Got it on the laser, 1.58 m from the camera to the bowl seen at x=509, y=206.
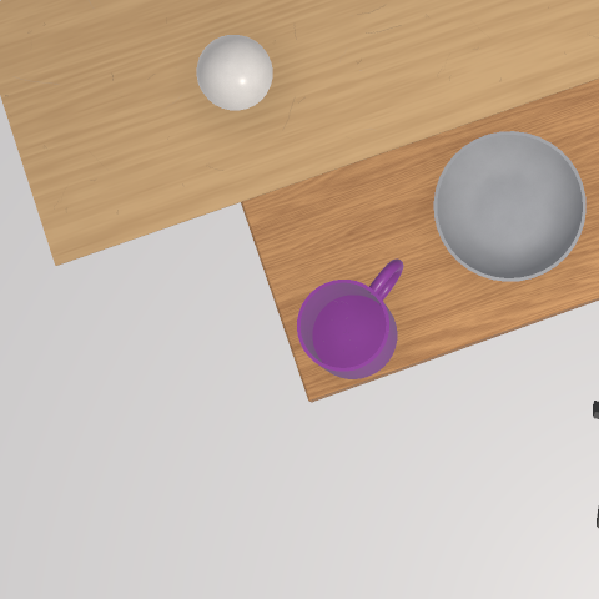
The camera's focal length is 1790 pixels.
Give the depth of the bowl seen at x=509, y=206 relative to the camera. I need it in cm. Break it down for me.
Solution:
Distance = 158.0 cm (as stated)
No estimate is needed, so the answer is 158.0 cm.
